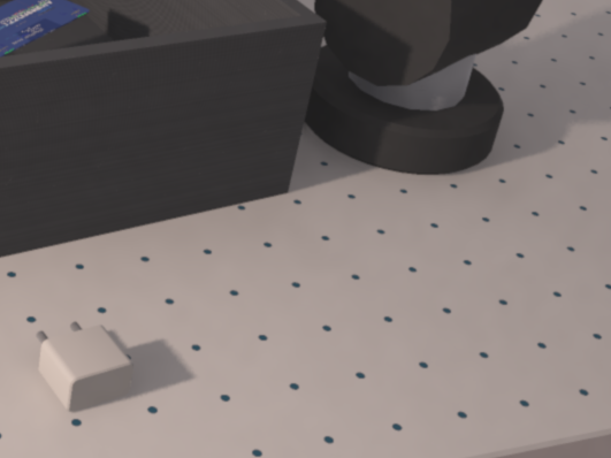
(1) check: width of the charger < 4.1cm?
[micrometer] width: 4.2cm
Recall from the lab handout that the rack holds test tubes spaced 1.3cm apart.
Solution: no
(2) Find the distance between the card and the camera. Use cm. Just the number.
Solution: 89.1
